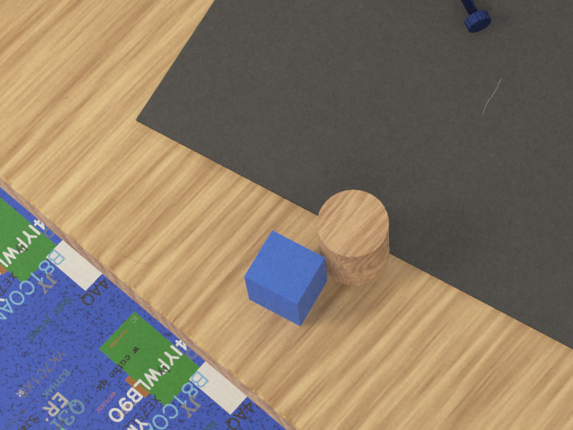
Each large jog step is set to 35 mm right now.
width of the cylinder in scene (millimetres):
36
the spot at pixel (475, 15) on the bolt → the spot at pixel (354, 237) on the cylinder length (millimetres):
161
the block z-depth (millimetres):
1022
